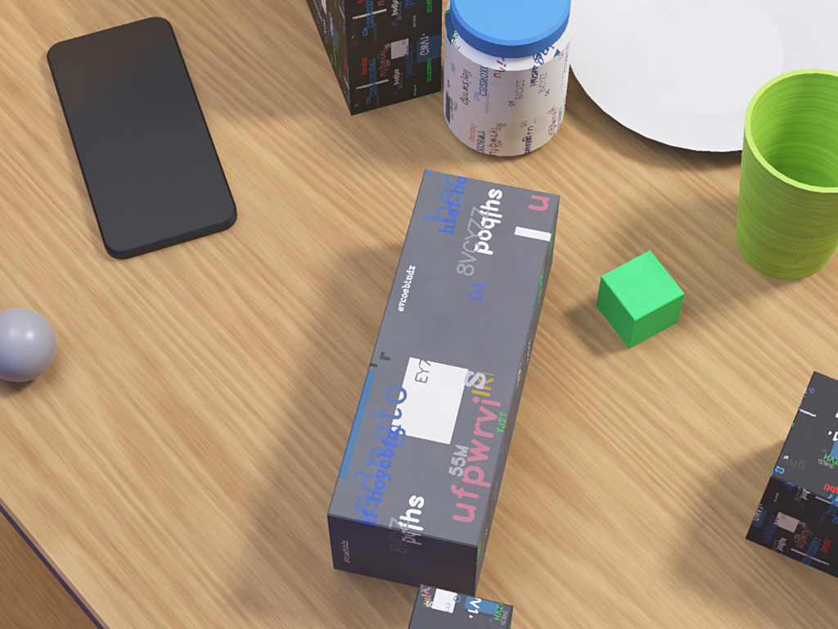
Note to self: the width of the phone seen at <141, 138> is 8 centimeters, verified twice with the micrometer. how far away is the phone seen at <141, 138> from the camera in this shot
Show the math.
Real size = 8.0 cm (your figure)
Edge pixels: (77, 156), (204, 117)
Apparent size = sqrt((204 - 77)^2 + (156 - 117)^2) = 133 px
Focal length ≈ 1730 px
Depth = focal length * real size / apparent size = 1730 * 8.0 / 133 = 104.1 cm
